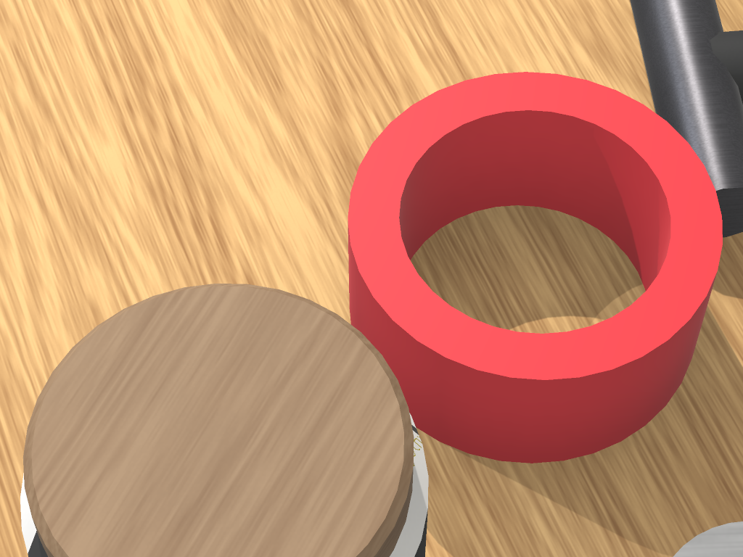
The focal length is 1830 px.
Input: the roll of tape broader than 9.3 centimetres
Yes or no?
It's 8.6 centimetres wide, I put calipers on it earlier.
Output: no
